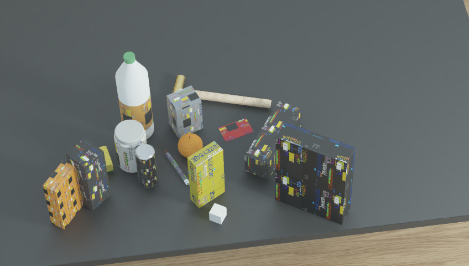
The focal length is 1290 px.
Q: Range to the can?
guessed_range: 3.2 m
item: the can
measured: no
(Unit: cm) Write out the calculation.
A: Physical size ≈ 5.3 cm
Opposite edges: (136, 167), (156, 164)
Apparent size = sqrt((156 - 136)^2 + (167 - 164)^2) = 20 px
Depth = focal length * physical size / apparent size = 1290 * 5.3 / 20 = 341.9 cm
